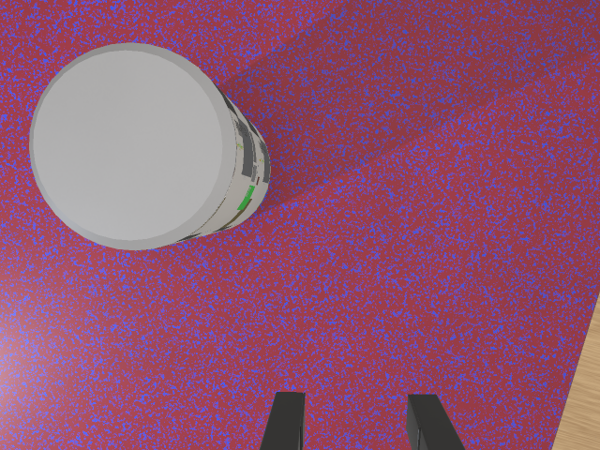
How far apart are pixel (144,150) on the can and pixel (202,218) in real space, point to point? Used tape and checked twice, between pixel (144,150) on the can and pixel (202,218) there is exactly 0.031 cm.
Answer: Roughly 0.031 m. The 0.031 cm figure must have the wrong number or unit.
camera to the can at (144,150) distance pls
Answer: Around 0.164 m
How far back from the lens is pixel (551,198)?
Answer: Around 0.263 m
